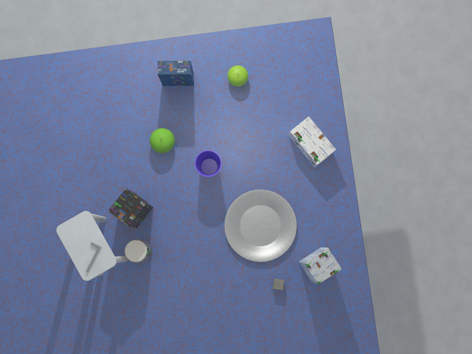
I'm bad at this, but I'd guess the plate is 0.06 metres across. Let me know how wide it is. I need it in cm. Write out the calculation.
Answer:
Depth ≈ 239.7 cm
Edge pixels: (224, 225), (296, 225)
Apparent size = 296 - 224 = 72 px
Focal length ≈ 830 px
True size = depth · apparent size / focal length = 239.7 · 72 / 830 = 20.8 cm
